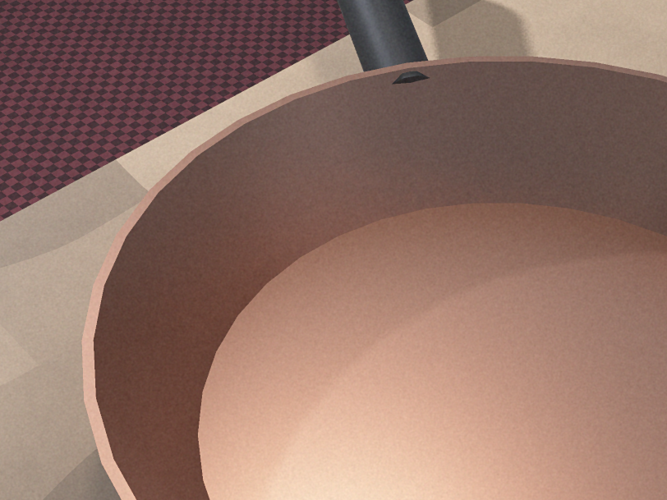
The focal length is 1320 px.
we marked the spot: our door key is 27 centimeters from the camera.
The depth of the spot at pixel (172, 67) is 171 centimeters.
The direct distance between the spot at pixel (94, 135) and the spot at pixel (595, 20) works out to 114 centimeters.
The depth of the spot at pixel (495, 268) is 42 centimeters.
